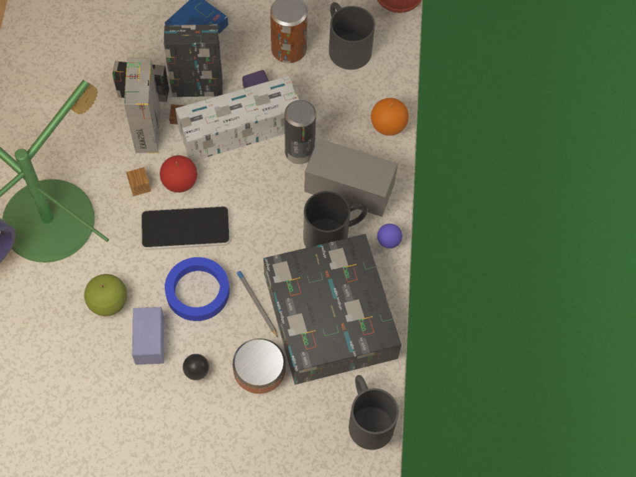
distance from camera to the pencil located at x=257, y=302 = 191 cm
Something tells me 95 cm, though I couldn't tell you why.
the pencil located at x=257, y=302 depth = 191 cm
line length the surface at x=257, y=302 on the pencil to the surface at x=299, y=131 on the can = 30 cm
